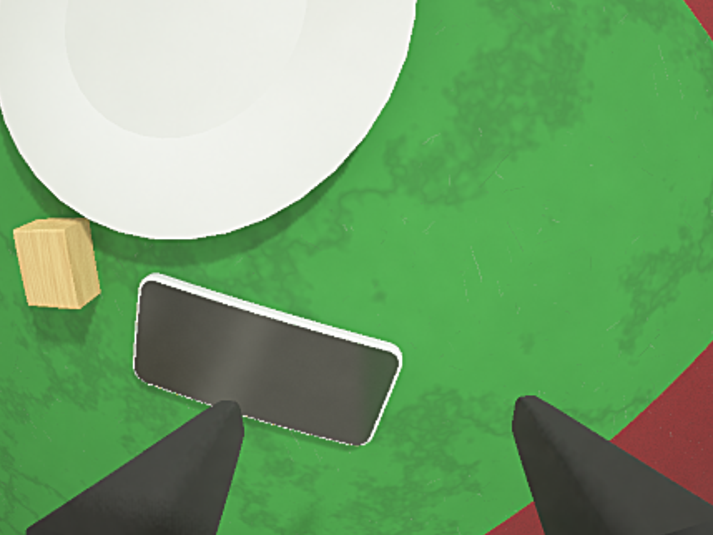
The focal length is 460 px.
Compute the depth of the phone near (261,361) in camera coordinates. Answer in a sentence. The range from the camera to the phone near (261,361) is 26.2 cm.
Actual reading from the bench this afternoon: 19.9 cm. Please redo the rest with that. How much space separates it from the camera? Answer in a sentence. The phone near (261,361) has a depth from the camera of 19.9 cm.
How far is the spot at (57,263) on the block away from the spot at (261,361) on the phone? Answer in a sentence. The 3D distance between the spot at (57,263) on the block and the spot at (261,361) on the phone comes to 10.1 cm.
